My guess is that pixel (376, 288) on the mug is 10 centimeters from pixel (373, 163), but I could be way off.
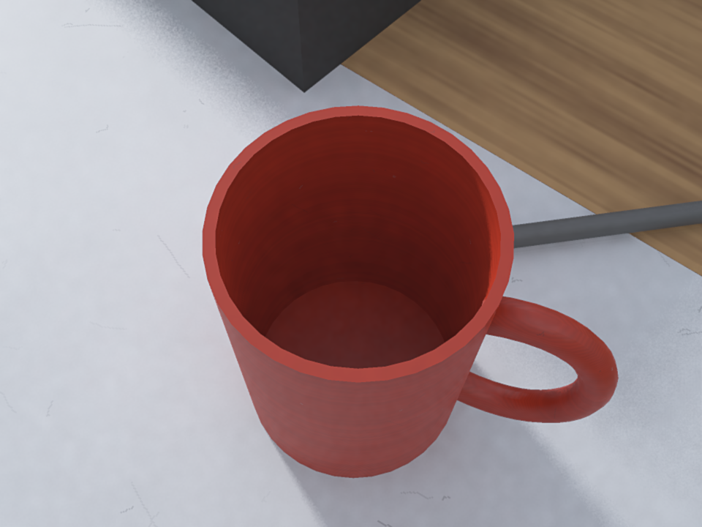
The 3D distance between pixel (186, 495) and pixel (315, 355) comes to 6 centimeters.
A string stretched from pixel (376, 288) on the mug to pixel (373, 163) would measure 8 centimeters.
